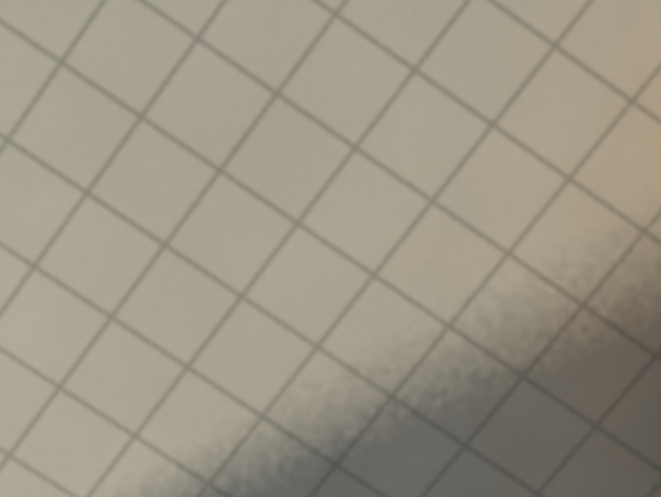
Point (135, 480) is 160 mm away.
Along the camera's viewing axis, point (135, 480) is 160 mm out.
